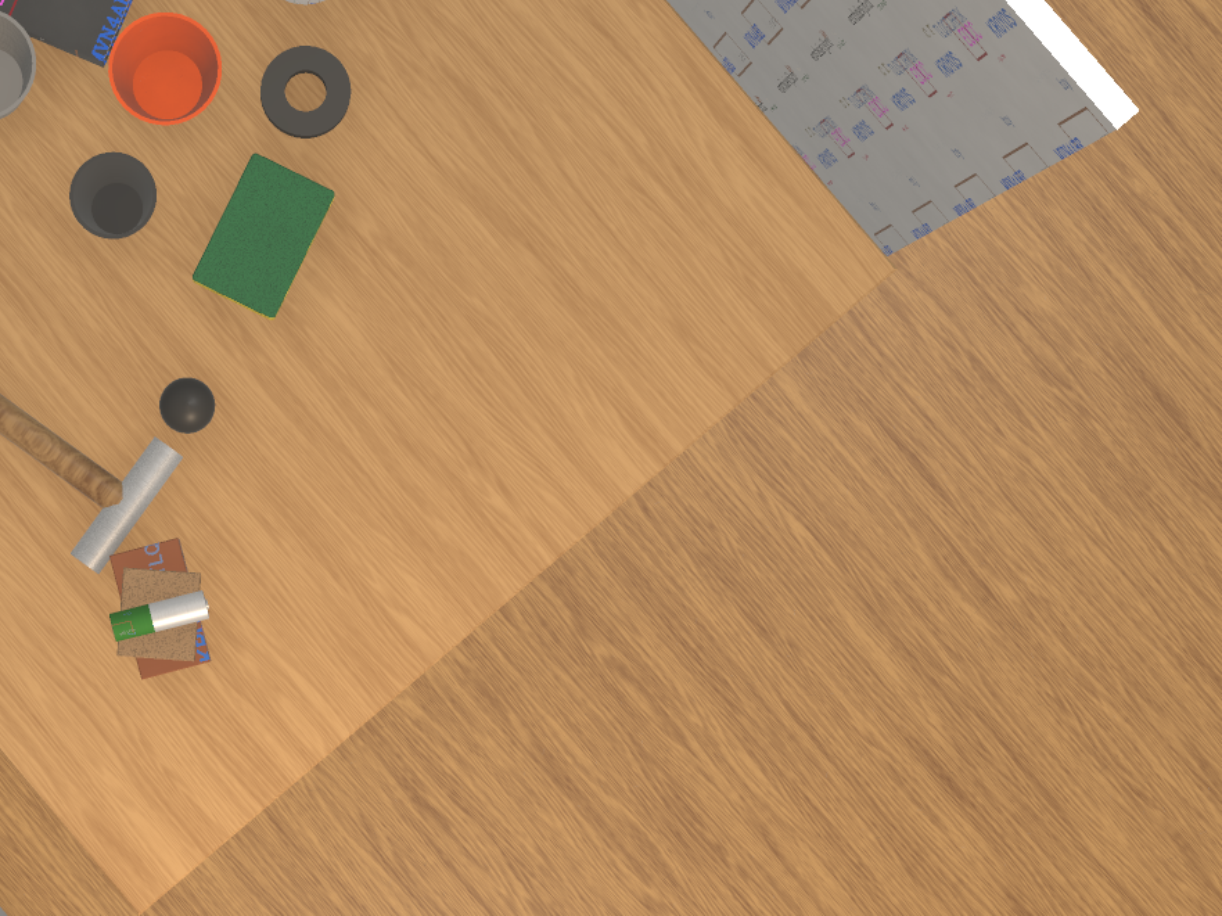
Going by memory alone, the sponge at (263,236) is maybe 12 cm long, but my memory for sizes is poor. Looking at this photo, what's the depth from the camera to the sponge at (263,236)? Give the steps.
True size ≈ 11.0 cm
Edges: (231, 301), (295, 172)
Size in pixels = √((295 − 231)² + (301 − 172)²) = 144 px
Focal length ≈ 4370 px
Distance from the camera = focal length × true size ÷ size in pixels = 4370 × 11.0 ÷ 144 = 333.8 cm
